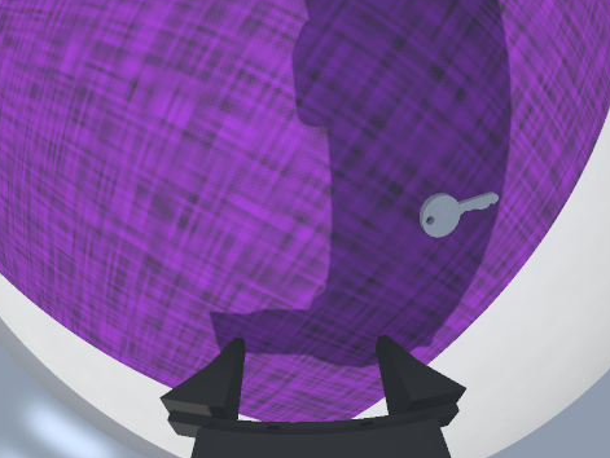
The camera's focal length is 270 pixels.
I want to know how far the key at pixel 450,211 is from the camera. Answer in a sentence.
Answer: It's roughly 106 mm from the lens.
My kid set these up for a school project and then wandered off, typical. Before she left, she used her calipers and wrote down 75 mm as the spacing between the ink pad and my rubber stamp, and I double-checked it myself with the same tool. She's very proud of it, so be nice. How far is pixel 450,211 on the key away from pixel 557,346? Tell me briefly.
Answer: Estimated: 238 mm.
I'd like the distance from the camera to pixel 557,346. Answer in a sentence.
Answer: The depth is 172 mm.
